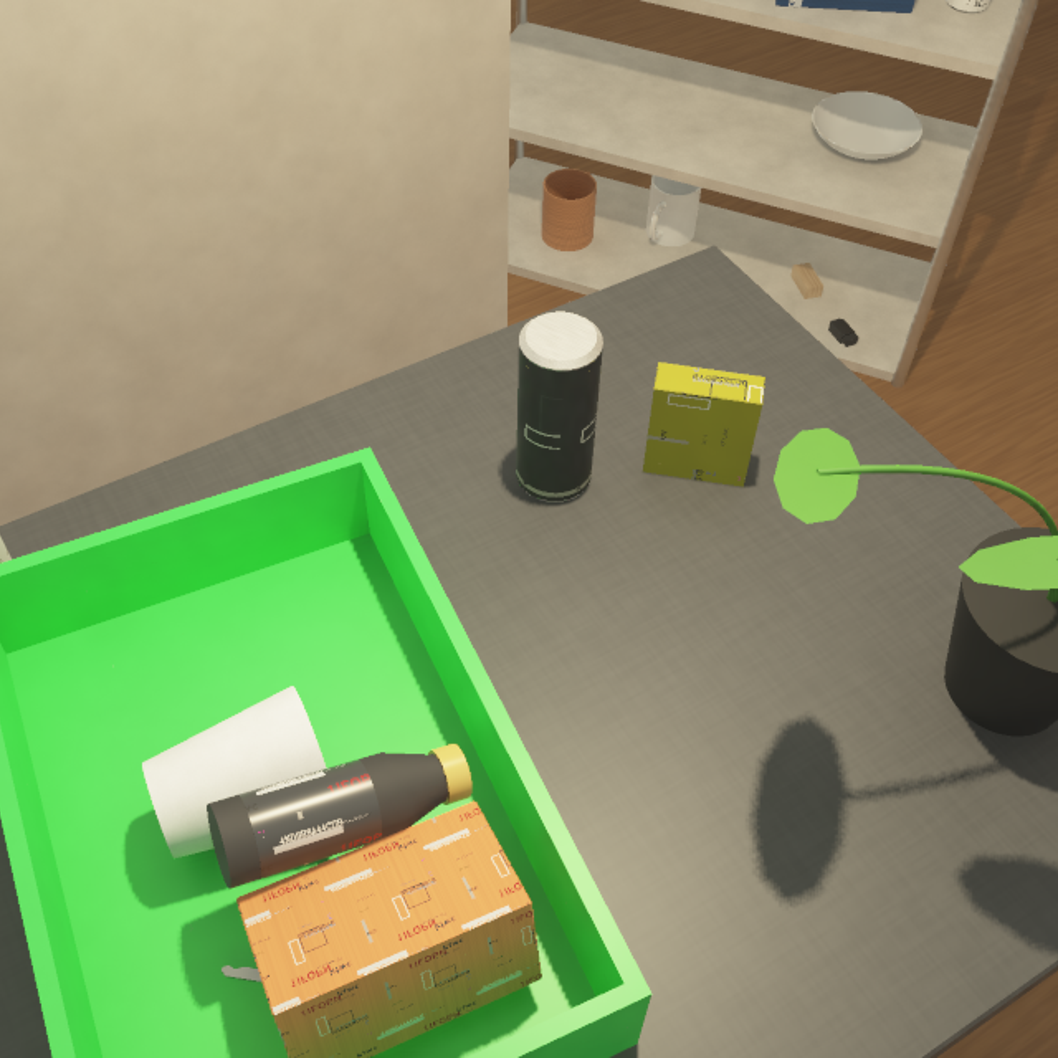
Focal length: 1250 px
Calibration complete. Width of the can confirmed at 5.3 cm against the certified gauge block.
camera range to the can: 84.3 cm
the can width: 5.3 cm
